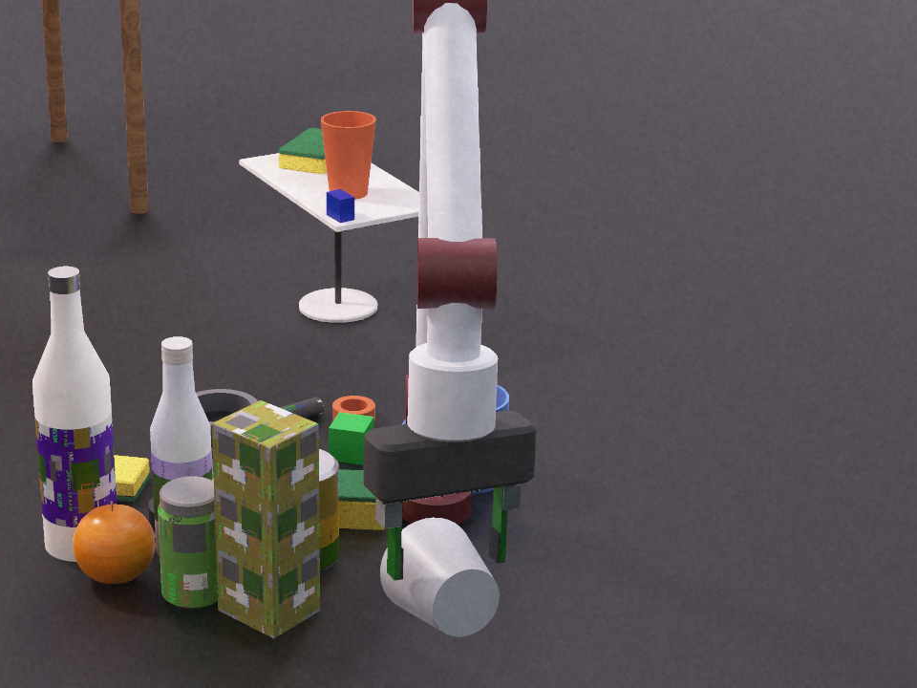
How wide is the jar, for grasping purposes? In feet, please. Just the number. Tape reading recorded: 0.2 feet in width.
0.2
